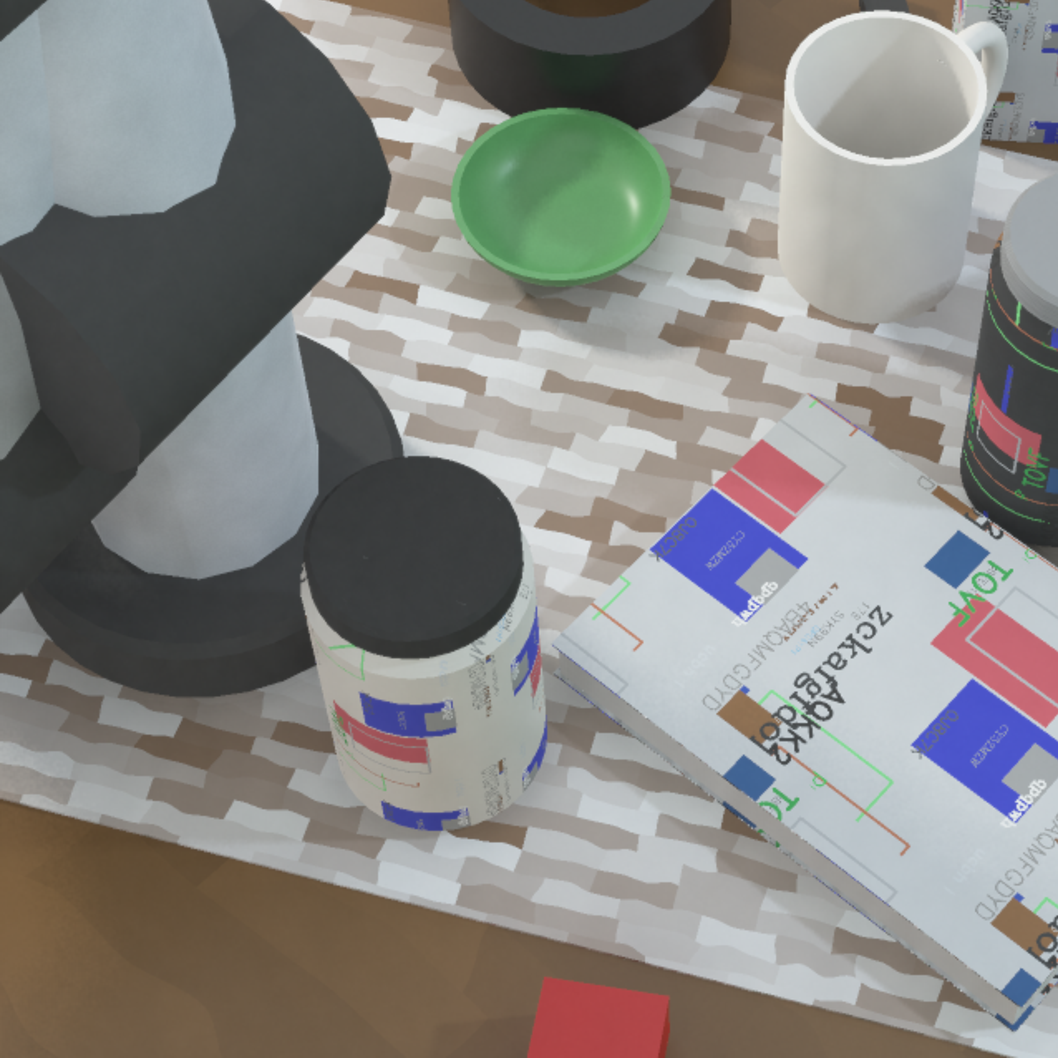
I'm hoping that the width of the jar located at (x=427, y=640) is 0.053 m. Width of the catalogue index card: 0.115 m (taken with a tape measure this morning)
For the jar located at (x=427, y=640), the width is 0.07 m.
